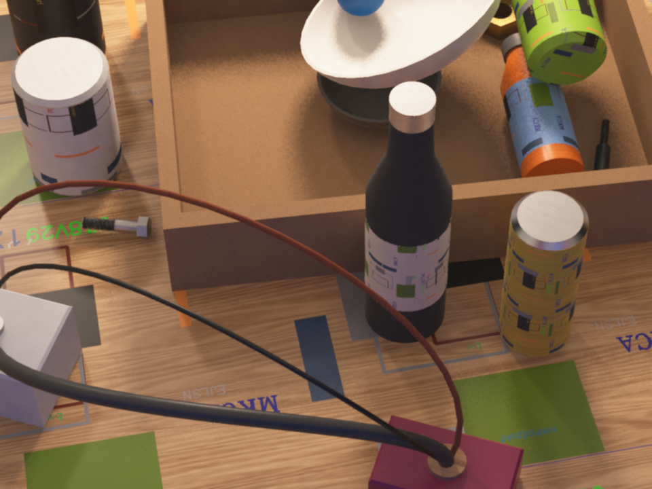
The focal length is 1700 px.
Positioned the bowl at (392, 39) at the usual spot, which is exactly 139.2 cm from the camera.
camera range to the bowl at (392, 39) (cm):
139.2
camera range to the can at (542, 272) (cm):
116.3
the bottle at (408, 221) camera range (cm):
114.6
